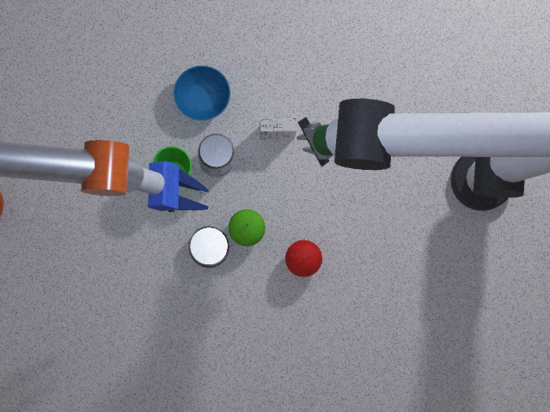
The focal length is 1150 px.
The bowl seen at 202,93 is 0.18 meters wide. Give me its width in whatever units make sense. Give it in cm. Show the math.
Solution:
Real size ≈ 18.0 cm (given)
So the width is 18.0 cm.
